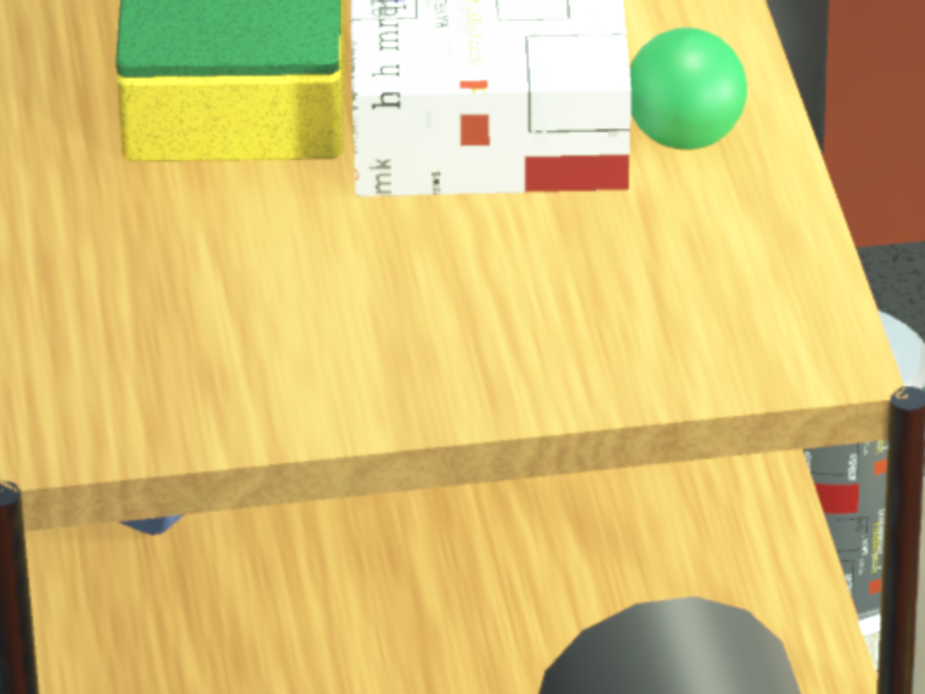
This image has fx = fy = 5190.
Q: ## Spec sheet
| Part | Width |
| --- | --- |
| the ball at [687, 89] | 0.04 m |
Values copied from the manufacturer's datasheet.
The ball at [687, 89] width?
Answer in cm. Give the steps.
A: Real span ~ 4.0 cm (given)
No estimate is needed, so the answer is 4.0 cm.
